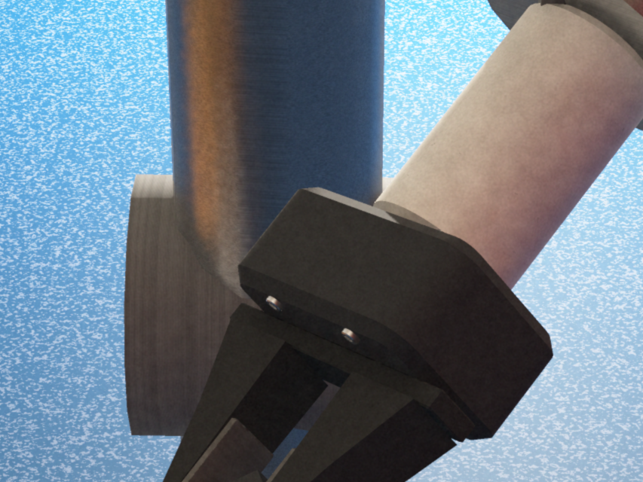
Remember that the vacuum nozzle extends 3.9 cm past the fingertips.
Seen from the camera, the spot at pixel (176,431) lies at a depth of 107.6 cm.
